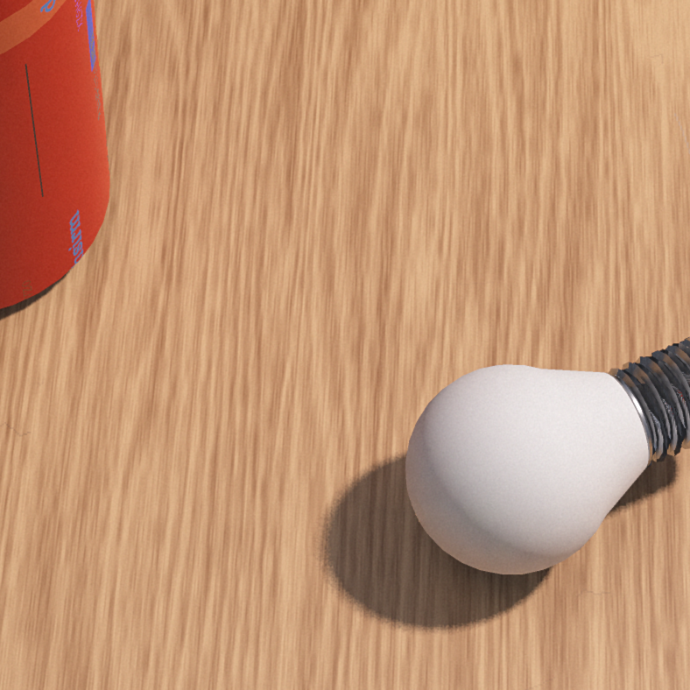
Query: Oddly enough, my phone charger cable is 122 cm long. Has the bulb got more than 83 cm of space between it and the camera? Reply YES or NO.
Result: NO
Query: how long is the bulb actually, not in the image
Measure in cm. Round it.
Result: 8 cm
